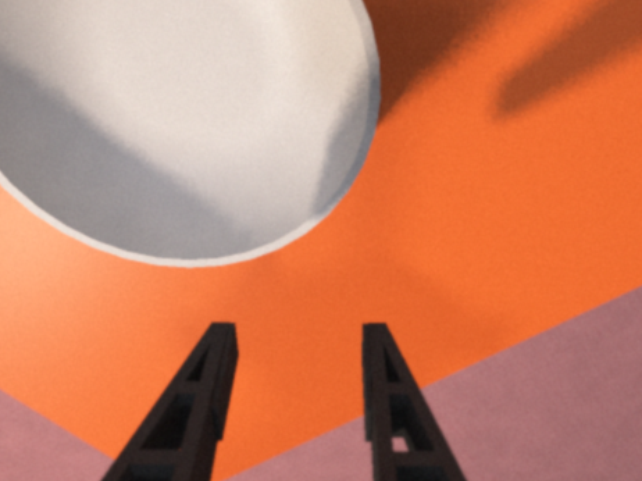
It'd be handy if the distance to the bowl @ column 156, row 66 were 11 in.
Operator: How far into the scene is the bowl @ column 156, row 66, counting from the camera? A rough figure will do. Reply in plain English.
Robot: The bowl @ column 156, row 66 sits 7 in from the camera.
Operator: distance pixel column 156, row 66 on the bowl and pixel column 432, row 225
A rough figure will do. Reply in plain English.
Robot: The direct distance between pixel column 156, row 66 on the bowl and pixel column 432, row 225 works out to 4 in.
